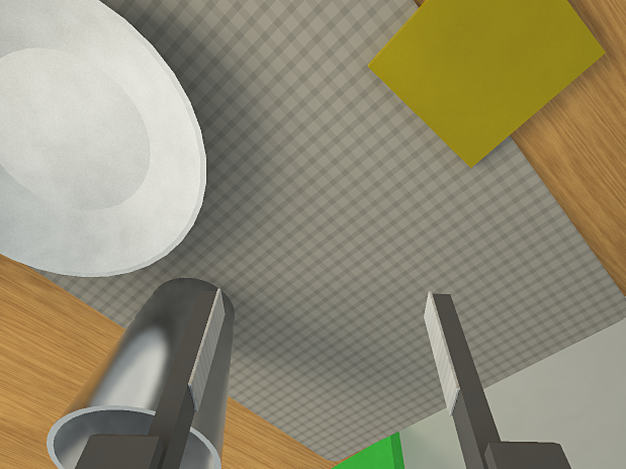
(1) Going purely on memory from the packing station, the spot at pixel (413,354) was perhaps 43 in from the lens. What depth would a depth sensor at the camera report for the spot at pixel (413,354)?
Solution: 12.4 in
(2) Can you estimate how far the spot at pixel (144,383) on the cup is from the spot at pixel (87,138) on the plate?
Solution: 5.1 in
